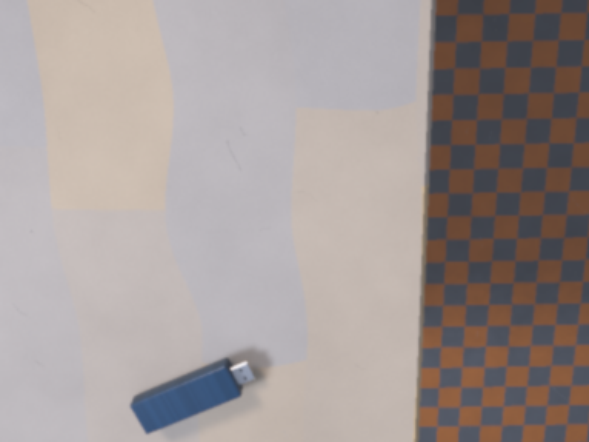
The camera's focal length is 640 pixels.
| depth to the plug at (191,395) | 0.24 m. |
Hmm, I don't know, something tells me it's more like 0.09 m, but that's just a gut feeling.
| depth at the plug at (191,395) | 0.24 m. |
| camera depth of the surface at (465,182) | 1.06 m. |
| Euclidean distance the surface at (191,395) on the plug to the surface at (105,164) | 0.09 m. |
